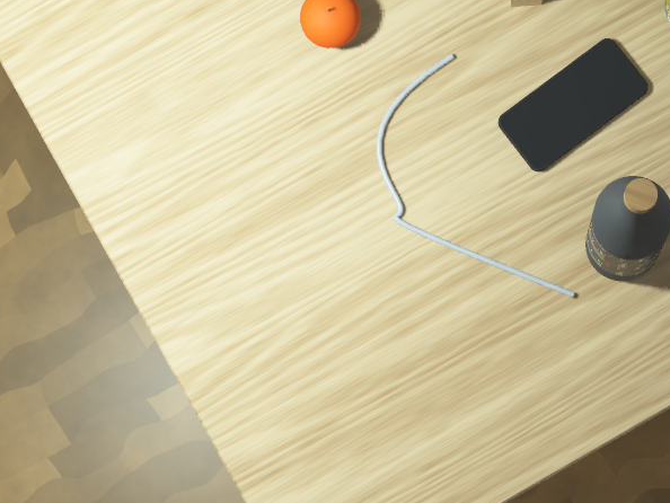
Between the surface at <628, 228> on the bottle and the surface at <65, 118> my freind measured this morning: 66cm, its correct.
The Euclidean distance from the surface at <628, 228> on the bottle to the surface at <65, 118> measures 66cm.
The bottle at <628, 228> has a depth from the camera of 247cm.
